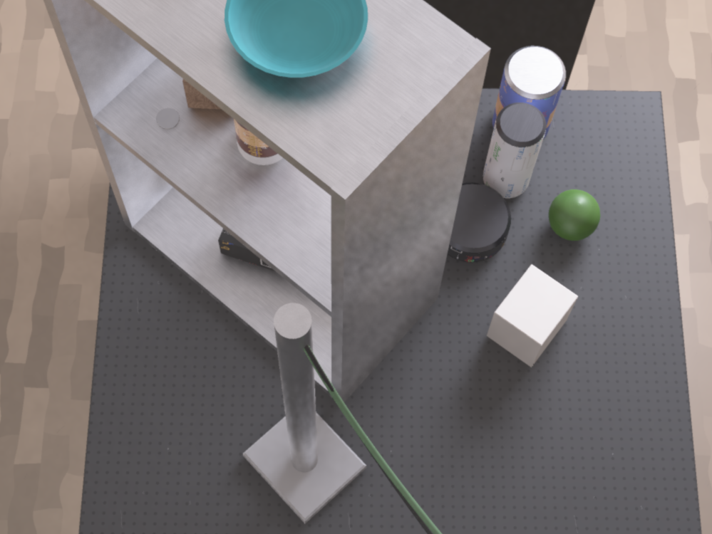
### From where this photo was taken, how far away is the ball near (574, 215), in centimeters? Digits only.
140.4

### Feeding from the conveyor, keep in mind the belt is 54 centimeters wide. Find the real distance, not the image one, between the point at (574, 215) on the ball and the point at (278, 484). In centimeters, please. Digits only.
42.8

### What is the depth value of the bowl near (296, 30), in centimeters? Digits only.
94.3

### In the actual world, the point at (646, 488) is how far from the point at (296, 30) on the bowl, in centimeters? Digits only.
66.6

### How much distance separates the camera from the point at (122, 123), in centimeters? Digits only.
120

